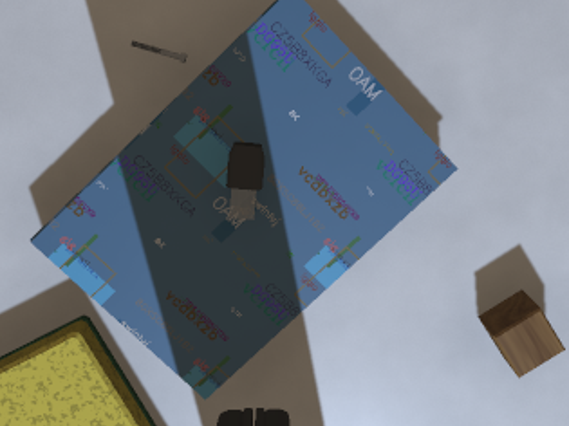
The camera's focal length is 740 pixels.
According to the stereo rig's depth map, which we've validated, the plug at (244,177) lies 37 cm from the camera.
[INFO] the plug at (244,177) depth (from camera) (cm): 37
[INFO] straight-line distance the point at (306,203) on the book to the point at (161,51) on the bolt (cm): 10.9
